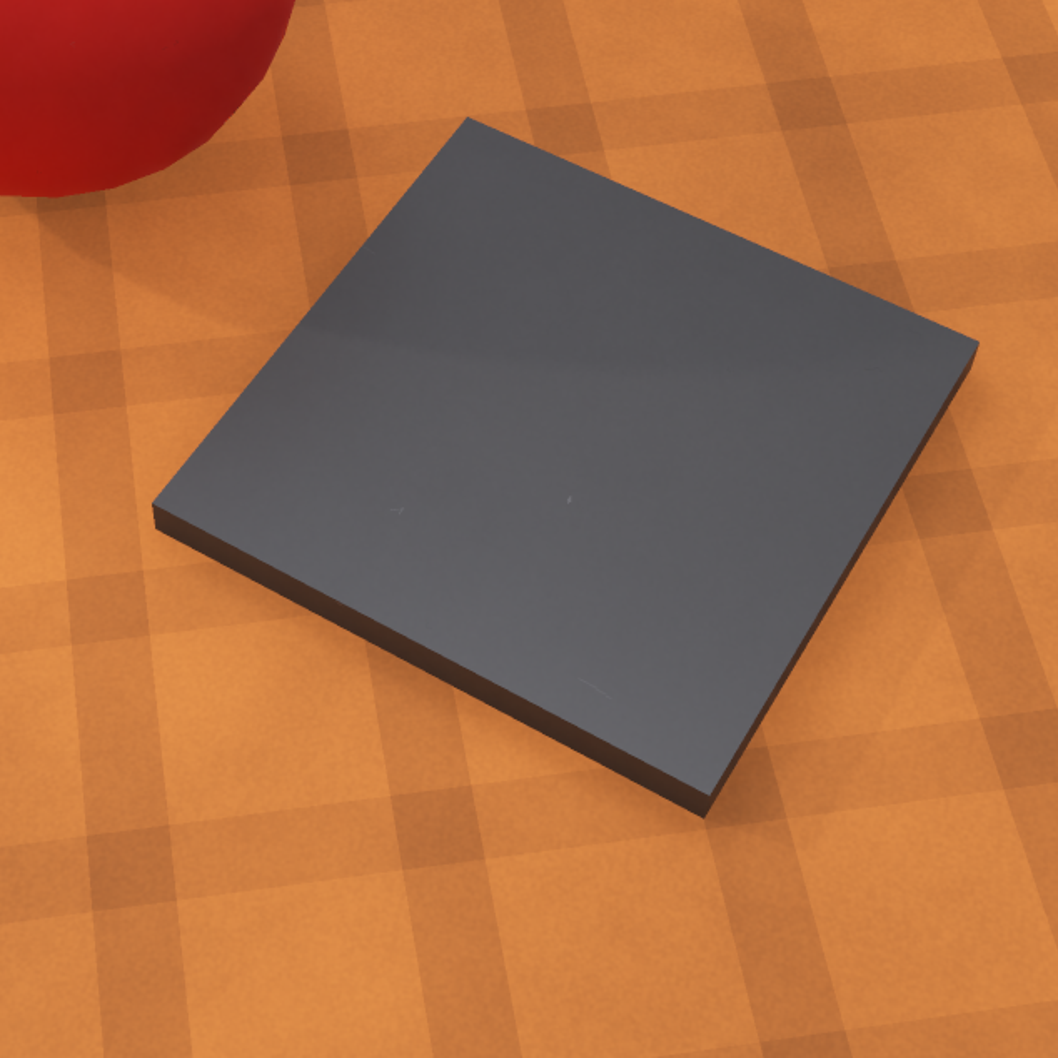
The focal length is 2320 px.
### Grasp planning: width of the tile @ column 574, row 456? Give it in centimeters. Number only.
8.3

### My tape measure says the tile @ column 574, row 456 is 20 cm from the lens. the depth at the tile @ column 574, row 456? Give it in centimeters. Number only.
20

